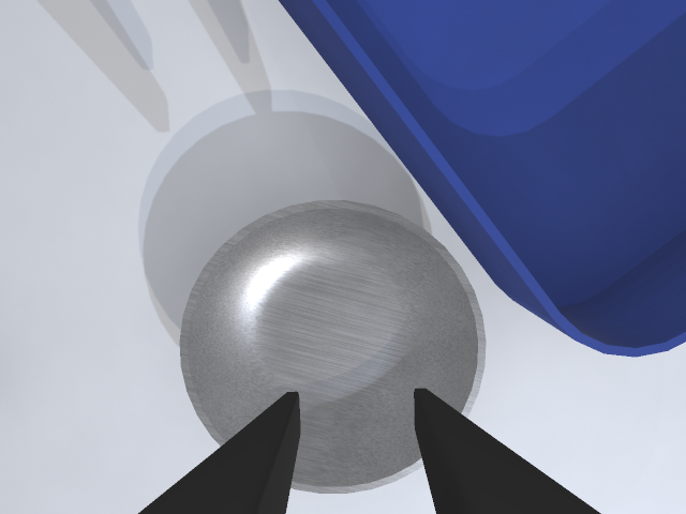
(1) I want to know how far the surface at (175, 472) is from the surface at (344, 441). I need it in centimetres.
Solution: Approx. 8 centimetres.
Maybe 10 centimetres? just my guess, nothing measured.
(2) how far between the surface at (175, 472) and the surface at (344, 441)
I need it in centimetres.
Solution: Approx. 8 centimetres.
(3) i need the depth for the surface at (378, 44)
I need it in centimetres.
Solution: Approx. 18 centimetres.
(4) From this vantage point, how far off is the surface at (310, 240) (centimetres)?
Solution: Approx. 19 centimetres.
